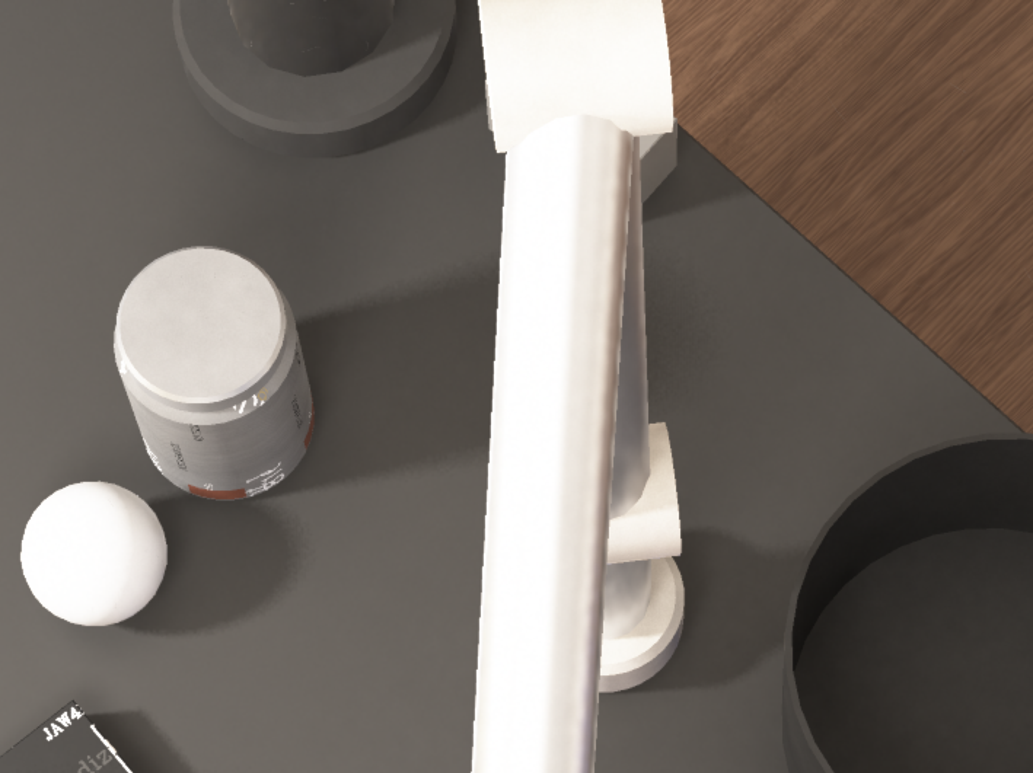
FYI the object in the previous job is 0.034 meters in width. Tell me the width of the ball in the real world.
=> 0.07 meters
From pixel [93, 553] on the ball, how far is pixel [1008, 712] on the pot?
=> 0.42 meters
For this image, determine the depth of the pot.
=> 1.72 meters
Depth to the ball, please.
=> 1.69 meters
